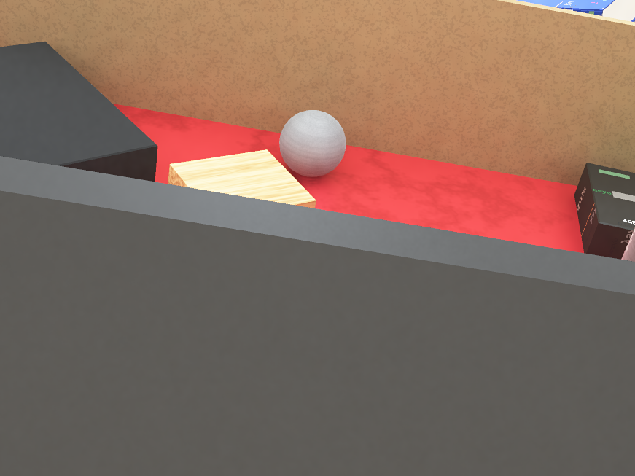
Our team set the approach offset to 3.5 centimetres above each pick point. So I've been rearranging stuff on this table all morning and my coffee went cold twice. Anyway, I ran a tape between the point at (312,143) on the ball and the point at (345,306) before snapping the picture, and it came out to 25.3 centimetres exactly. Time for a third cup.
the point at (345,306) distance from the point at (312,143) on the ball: 25.3 centimetres
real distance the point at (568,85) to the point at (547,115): 2.2 centimetres
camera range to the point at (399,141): 58.6 centimetres
